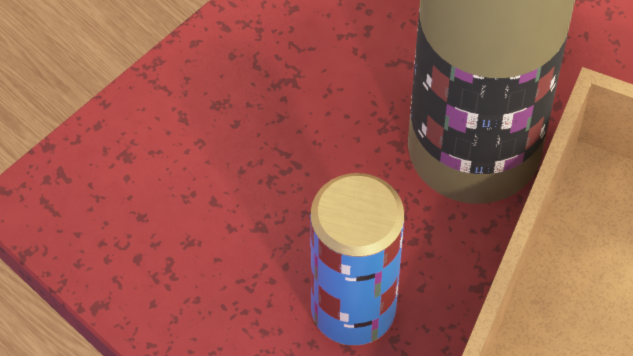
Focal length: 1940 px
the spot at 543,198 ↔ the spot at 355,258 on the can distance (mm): 142
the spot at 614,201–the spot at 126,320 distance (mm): 321
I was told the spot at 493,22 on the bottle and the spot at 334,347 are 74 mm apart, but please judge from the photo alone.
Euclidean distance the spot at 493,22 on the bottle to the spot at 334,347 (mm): 250
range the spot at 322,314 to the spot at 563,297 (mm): 156
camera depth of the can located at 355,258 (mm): 1086
